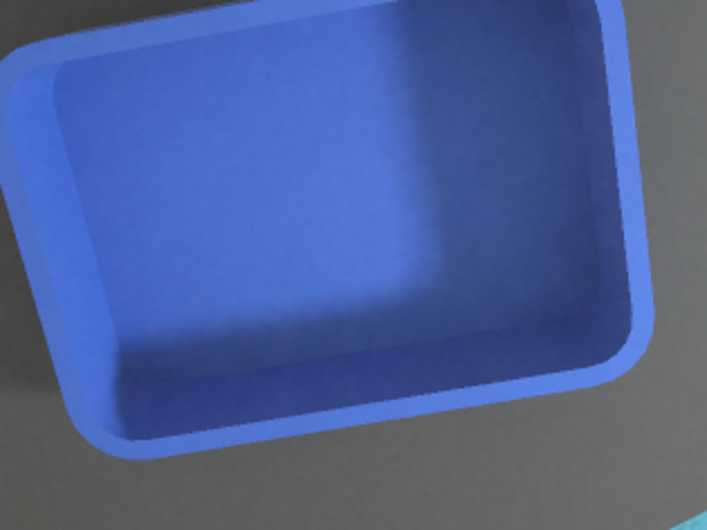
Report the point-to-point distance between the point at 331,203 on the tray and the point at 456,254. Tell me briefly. Roughly 1.8 in in a straight line.
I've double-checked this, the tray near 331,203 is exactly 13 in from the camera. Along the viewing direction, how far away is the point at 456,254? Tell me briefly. It's 13.2 in away.
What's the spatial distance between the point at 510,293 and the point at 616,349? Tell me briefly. I get 1.9 in.
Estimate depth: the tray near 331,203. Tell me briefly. That's given as 13 in.
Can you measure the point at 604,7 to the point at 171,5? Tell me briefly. It comes to 5.4 in.
